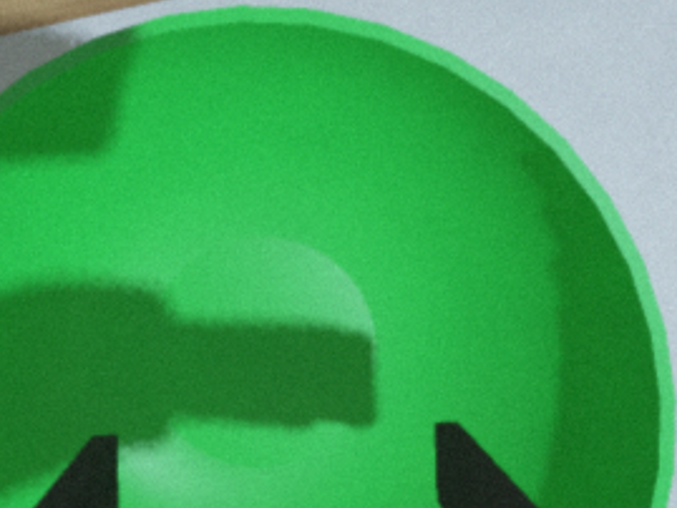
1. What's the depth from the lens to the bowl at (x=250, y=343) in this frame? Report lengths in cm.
16 cm.
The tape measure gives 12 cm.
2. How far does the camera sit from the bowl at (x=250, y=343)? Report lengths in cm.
12 cm.
